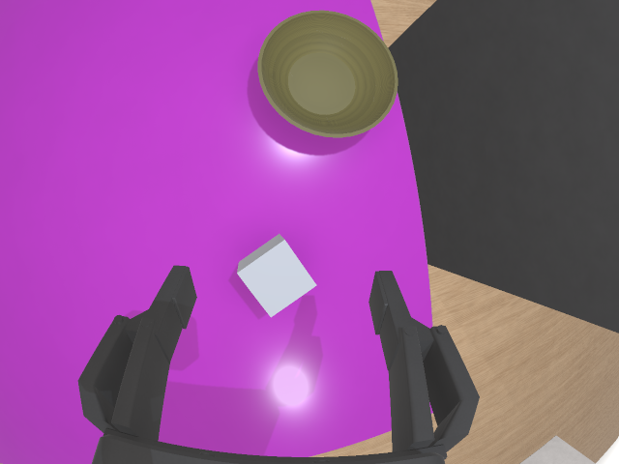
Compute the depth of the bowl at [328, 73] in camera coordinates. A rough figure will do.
Along the camera's viewing axis, the bowl at [328, 73] is 26 centimetres out.

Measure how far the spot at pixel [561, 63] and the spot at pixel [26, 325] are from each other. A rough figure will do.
Measured point to point, the spot at pixel [561, 63] and the spot at pixel [26, 325] are 82 centimetres apart.

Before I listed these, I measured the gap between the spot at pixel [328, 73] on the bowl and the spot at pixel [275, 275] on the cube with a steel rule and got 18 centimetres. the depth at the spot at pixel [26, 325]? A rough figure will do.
Measured from the camera, the spot at pixel [26, 325] is 22 centimetres away.

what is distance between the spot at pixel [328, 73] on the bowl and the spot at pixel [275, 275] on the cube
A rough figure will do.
A straight line from the spot at pixel [328, 73] on the bowl to the spot at pixel [275, 275] on the cube would be 18 centimetres long.

